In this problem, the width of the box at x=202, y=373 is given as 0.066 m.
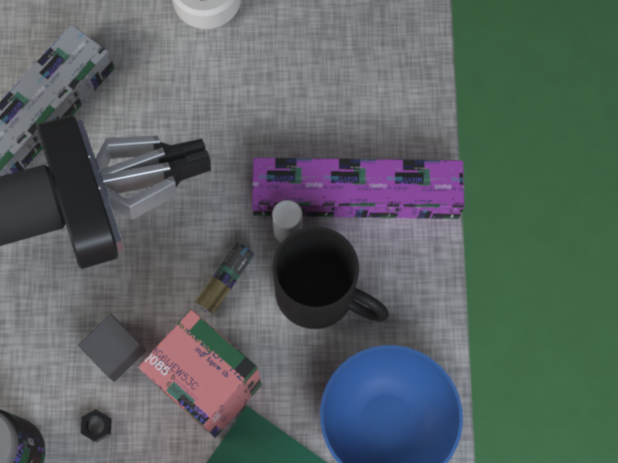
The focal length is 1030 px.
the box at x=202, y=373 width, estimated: 0.066 m
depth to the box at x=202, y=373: 0.851 m
